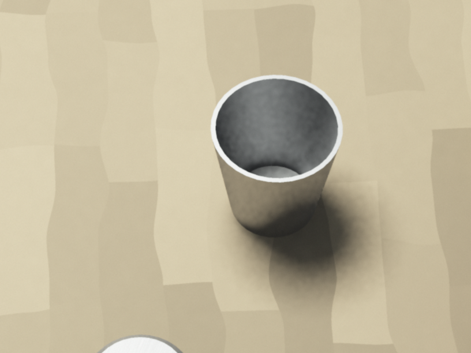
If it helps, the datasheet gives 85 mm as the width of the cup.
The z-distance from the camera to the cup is 1085 mm.
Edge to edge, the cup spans 85 mm.
